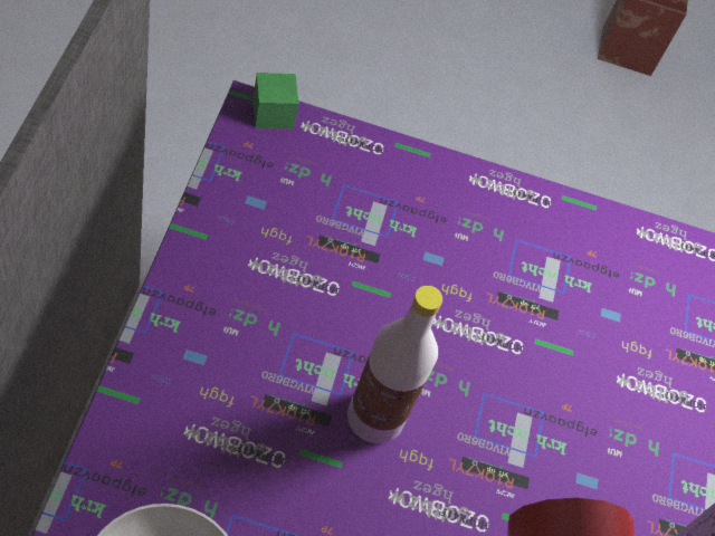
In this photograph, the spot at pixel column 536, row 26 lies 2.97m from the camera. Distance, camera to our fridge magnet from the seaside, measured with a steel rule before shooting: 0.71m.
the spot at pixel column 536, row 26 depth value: 2.97m
